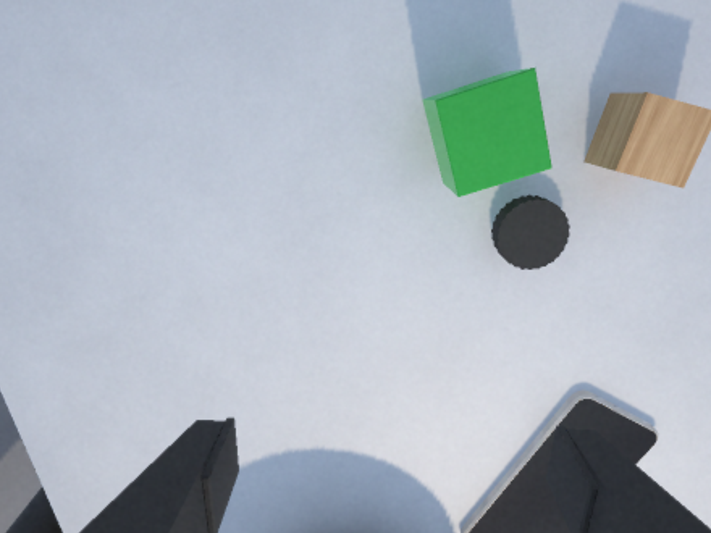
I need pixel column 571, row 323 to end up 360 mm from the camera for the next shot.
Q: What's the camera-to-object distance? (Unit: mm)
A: 305 mm
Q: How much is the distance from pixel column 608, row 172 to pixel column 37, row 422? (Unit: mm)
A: 378 mm
